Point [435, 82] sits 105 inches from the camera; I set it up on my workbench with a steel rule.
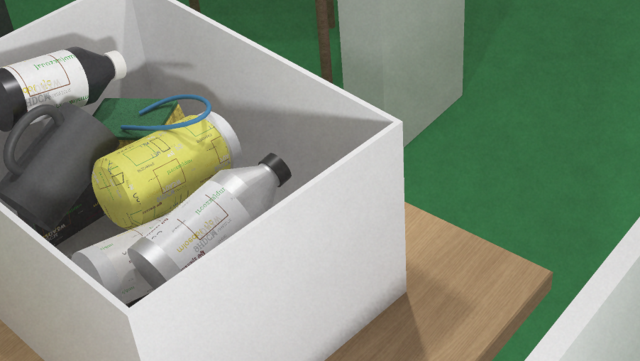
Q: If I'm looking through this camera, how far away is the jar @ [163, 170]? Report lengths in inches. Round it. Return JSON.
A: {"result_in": 40}
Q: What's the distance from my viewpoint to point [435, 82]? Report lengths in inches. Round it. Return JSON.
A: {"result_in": 105}
